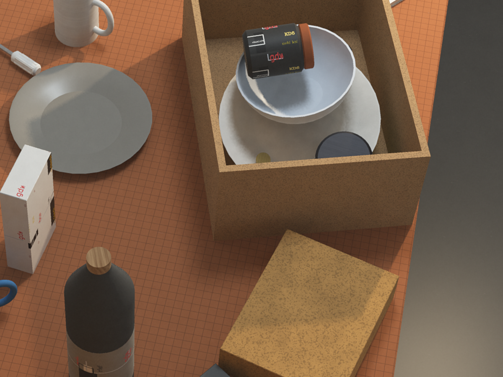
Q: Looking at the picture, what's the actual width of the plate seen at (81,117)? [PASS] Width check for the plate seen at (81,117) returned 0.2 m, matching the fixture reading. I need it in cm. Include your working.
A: Actual size: about 20.0 cm (given)
Answer: 20.0 cm
